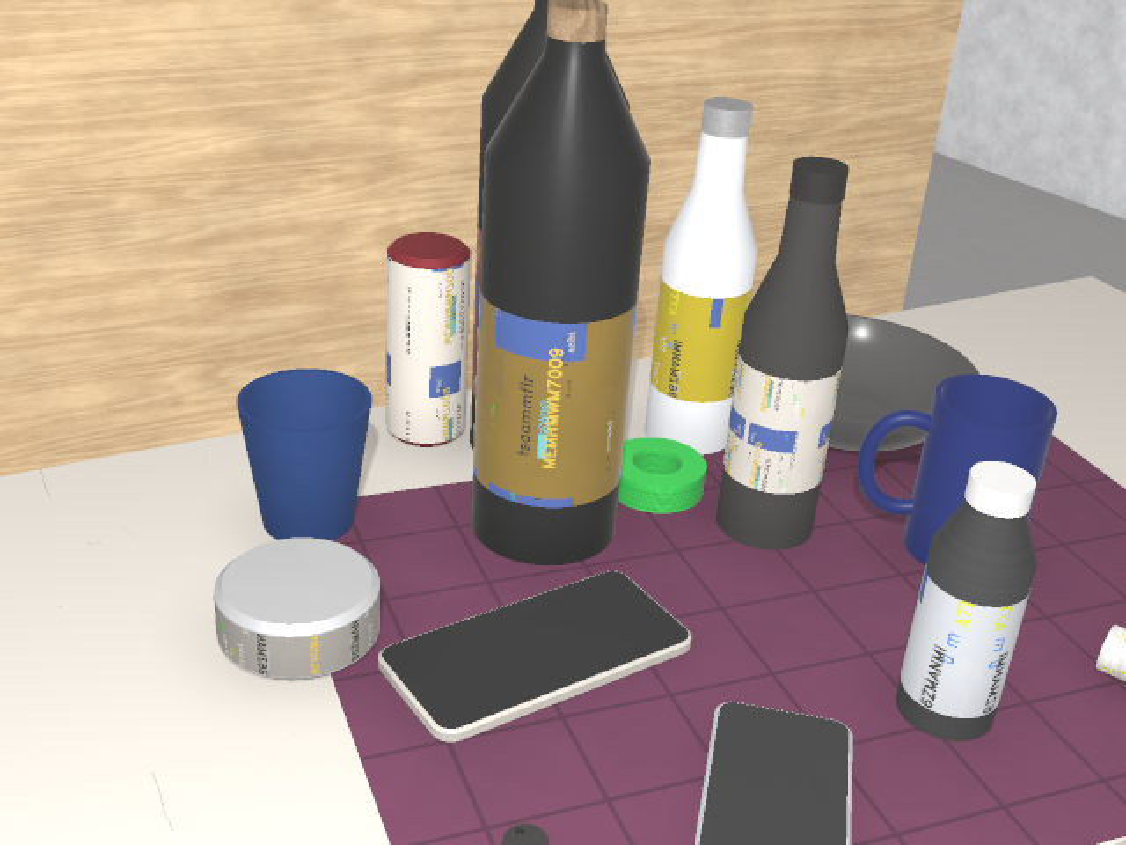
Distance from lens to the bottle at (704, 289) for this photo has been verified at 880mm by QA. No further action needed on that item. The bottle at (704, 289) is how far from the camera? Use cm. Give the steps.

Depth ≈ 88.0 cm (your figure)
No estimate is needed, so the answer is 88.0 cm.
